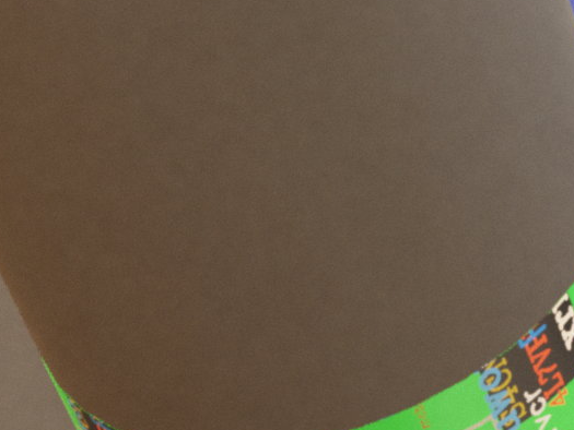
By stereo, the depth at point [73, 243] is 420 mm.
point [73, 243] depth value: 420 mm.
